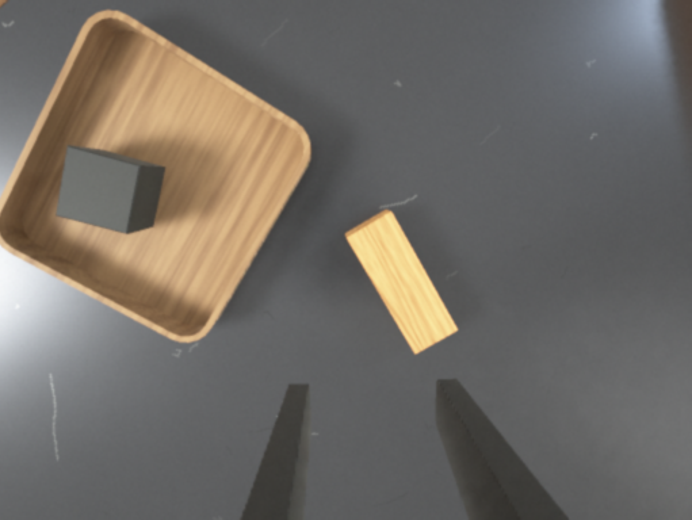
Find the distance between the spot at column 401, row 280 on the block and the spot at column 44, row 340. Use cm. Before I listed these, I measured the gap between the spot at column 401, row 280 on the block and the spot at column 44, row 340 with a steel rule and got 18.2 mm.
It looks closer to 18.2 cm, so I'd double-check that 18.2 mm.
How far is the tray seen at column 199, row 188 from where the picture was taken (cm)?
20.7 cm
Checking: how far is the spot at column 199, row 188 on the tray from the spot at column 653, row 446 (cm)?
28.5 cm
